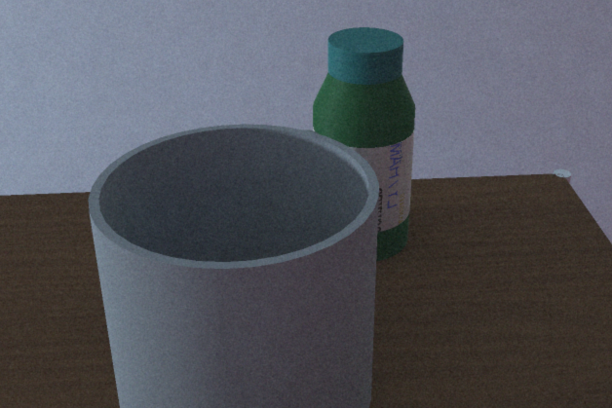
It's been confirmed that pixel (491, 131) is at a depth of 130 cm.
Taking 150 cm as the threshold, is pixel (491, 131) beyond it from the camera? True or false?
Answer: False.
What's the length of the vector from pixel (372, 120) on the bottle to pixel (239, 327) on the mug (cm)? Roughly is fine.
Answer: 15 cm
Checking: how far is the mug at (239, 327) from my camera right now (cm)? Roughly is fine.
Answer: The camera is 26 cm from the mug at (239, 327).
